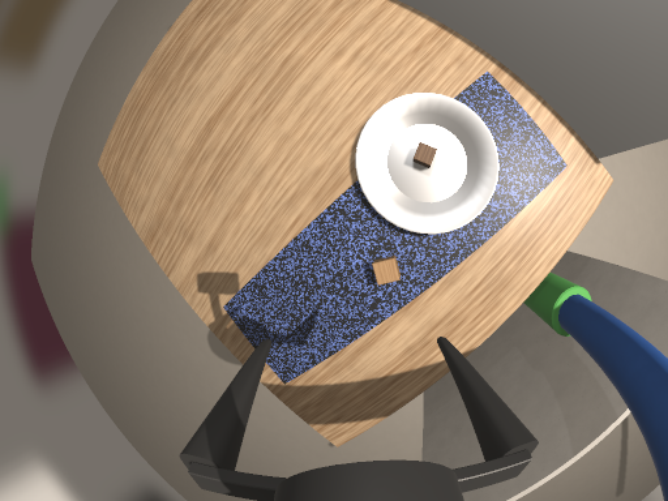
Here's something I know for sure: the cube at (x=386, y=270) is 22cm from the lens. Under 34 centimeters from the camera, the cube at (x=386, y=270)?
Yep.
